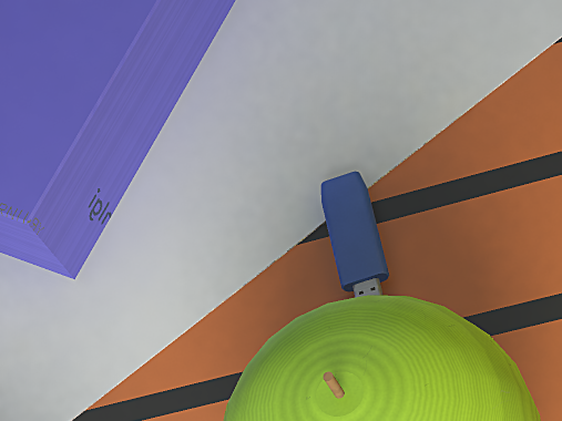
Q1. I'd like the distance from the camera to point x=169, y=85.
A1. 59.2 cm

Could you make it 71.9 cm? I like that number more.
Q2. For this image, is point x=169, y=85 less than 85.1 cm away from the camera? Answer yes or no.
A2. yes

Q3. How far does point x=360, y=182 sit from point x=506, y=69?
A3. 5.8 cm

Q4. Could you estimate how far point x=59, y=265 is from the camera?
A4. 56.9 cm

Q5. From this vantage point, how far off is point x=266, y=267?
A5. 55.6 cm

